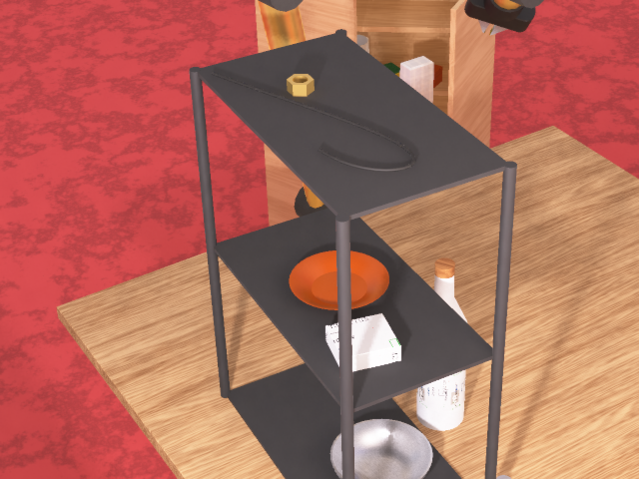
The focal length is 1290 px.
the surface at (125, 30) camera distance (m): 5.33
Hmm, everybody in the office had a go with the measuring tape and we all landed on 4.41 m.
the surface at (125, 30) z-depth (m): 4.41
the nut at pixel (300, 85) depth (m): 1.42
